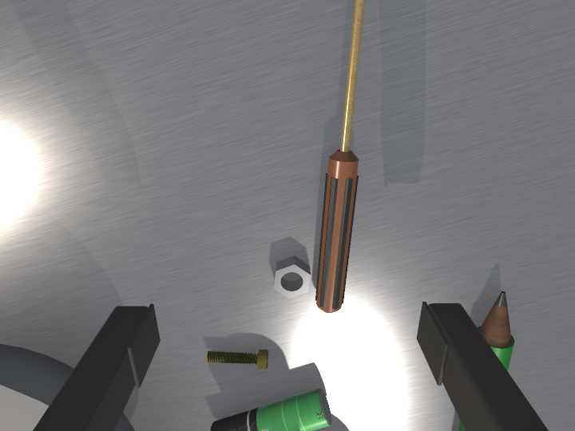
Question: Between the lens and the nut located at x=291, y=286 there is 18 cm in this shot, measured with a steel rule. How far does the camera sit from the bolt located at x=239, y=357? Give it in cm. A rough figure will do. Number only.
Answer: 19

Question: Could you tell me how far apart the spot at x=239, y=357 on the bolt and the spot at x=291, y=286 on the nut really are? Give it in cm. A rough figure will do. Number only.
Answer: 5

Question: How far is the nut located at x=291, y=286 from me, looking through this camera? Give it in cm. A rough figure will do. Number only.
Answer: 18

